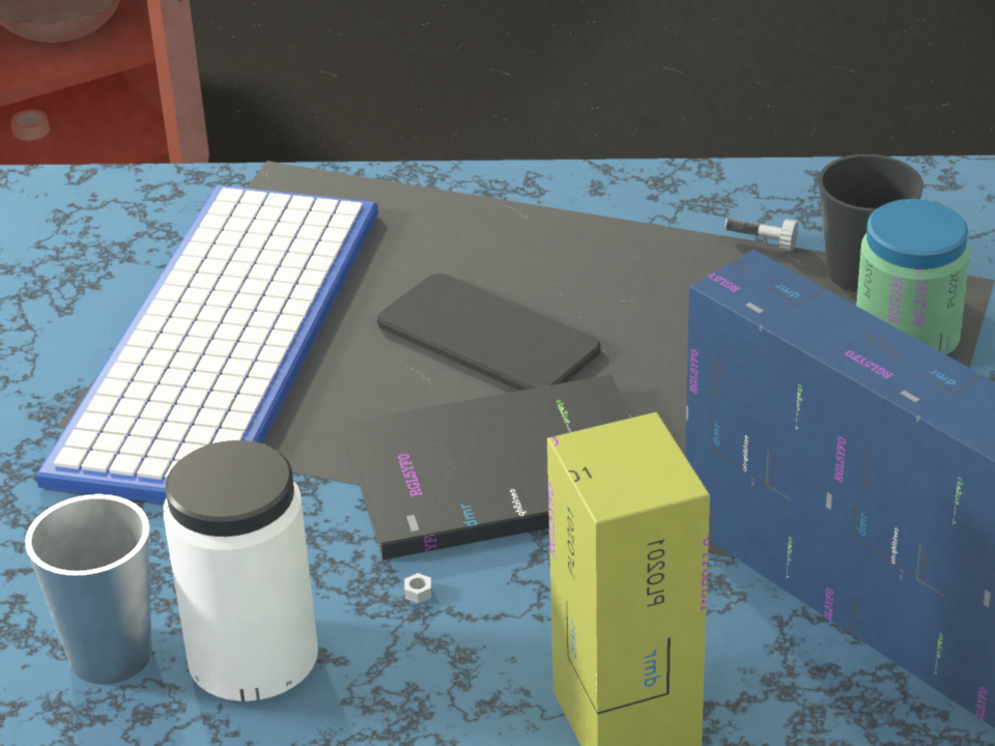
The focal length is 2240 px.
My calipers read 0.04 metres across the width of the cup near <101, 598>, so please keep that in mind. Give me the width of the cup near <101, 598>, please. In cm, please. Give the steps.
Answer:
Actual size ≈ 4.0 cm (given)
Answer: 4.0 cm
